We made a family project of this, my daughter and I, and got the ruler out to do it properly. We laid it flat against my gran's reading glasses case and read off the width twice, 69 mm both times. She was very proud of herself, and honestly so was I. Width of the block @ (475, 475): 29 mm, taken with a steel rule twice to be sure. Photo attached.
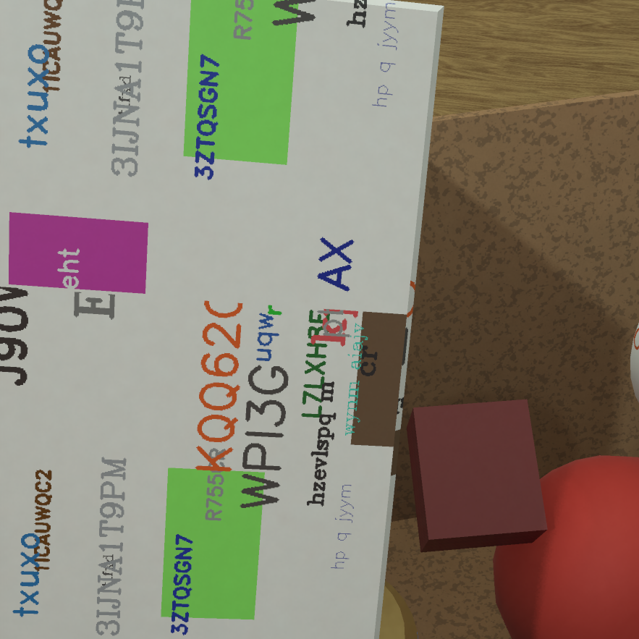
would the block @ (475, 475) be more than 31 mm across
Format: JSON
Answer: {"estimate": false}
